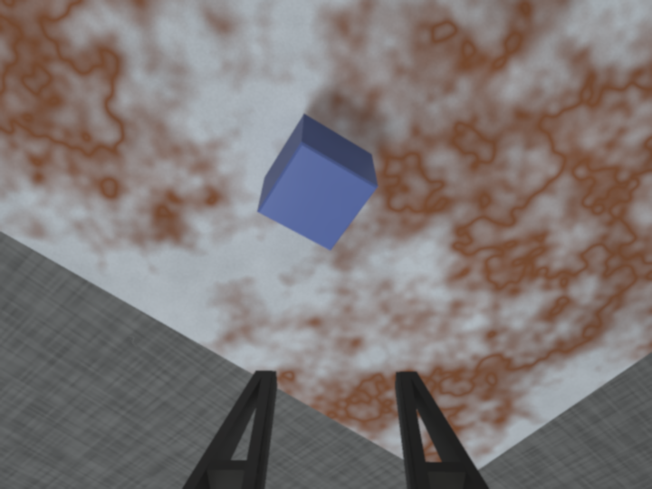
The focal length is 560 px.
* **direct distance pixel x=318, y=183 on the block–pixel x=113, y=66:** 8.6 centimetres
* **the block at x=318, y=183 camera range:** 19.1 centimetres
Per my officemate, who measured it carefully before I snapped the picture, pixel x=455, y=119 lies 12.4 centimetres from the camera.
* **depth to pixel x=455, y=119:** 12.4 centimetres
